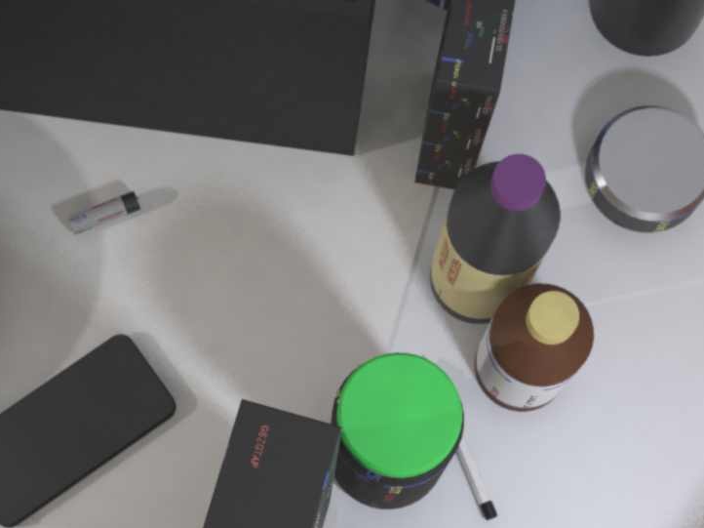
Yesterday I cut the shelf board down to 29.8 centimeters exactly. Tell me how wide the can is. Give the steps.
Depth ≈ 101.7 cm
Edge pixels: (596, 138), (702, 199)
Span in the image = √((702 − 596)² + (199 − 138)²) = 122 px
Focal length ≈ 1480 px
Physical span = depth × span in the image ÷ focal length = 101.7 × 122 ÷ 1480 = 8.4 cm
